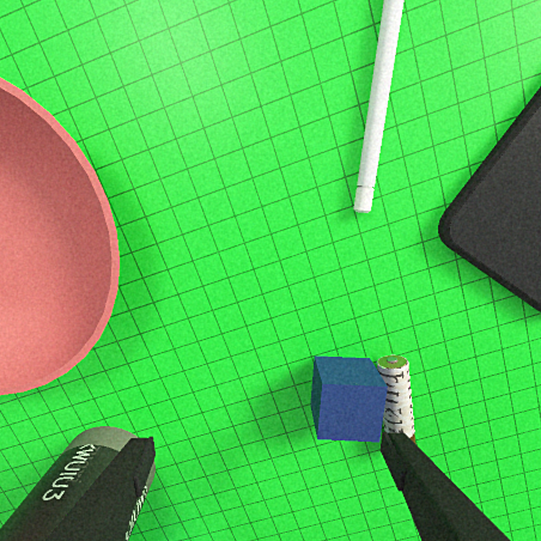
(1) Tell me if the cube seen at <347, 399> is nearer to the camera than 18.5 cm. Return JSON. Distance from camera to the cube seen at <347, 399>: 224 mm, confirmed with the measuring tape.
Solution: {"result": false}
